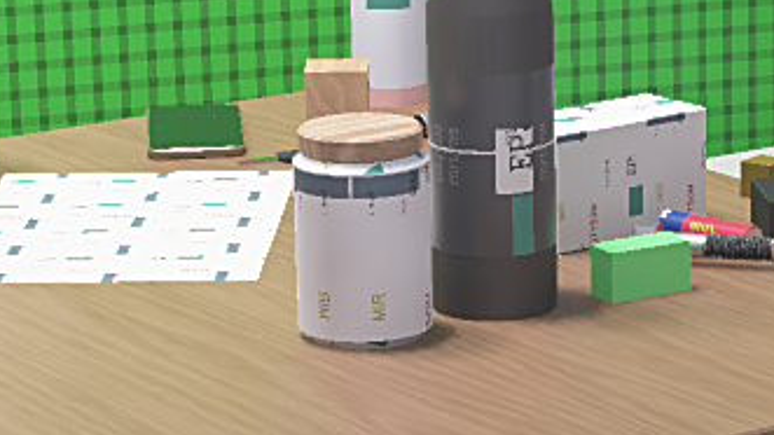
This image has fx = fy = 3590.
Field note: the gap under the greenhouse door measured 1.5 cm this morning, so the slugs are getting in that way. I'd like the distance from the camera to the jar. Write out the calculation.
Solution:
Actual size ≈ 13.8 cm
Edge pixels: (359, 113), (365, 346)
Size in the image = √((365 - 359)² + (346 - 113)²) = 233 px
Depth = focal length × actual size / size in the image = 3590 × 13.8 / 233 = 212.6 cm
